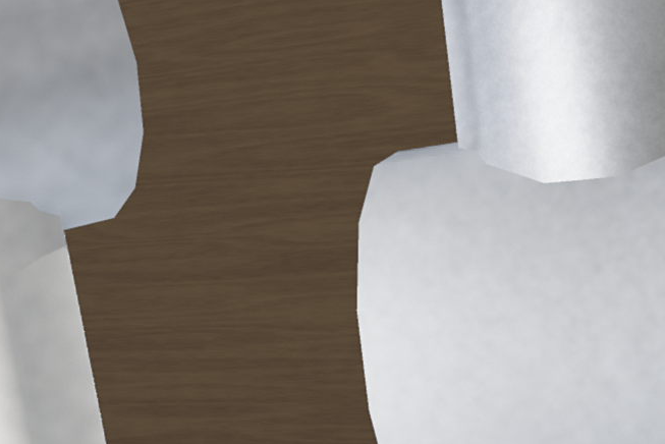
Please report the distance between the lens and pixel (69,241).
roughly 5337 millimetres
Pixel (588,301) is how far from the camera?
roughly 637 millimetres
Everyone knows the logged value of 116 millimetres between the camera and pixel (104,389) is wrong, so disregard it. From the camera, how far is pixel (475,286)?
roughly 645 millimetres
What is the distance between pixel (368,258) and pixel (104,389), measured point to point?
roughly 4730 millimetres
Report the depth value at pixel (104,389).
roughly 5360 millimetres
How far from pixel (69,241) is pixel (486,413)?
roughly 4720 millimetres
